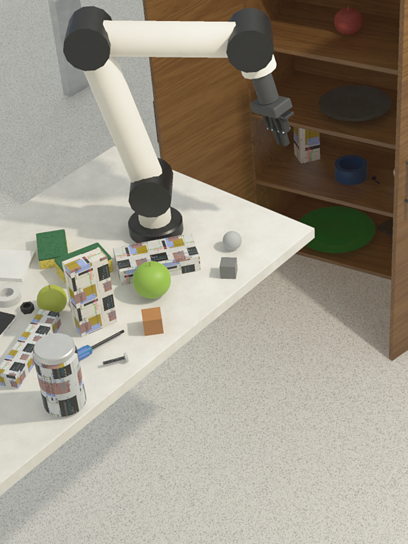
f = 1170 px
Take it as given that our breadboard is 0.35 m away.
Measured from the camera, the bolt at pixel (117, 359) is 2.33 m away.
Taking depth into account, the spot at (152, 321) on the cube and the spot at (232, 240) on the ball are 0.31 m apart.
